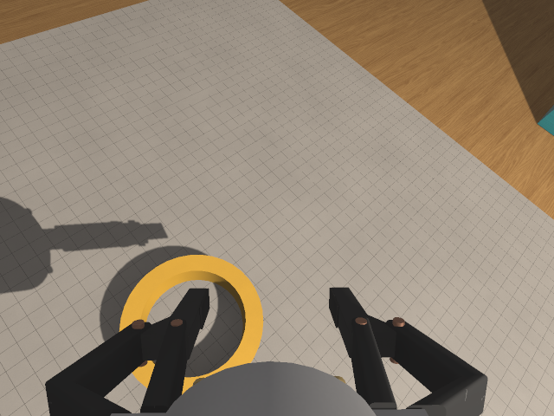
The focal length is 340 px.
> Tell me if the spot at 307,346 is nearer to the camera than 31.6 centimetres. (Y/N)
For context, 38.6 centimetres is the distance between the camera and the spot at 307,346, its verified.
N
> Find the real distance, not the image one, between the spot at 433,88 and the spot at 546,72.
122.7 centimetres
